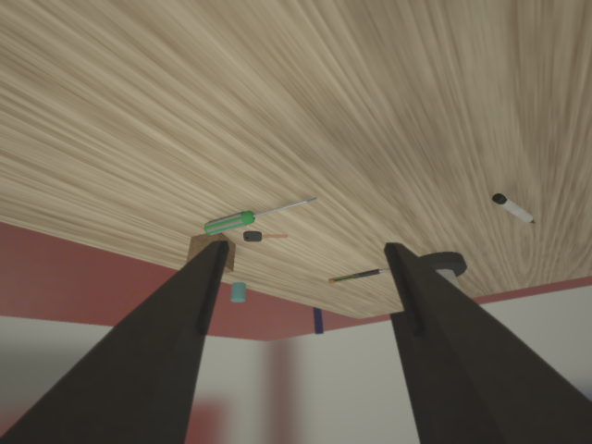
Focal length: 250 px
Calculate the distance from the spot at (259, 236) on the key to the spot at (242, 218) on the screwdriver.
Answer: 5.3 centimeters.
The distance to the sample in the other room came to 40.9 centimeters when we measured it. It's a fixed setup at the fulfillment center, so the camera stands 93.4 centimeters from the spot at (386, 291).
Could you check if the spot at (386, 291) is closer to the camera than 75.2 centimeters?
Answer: No.
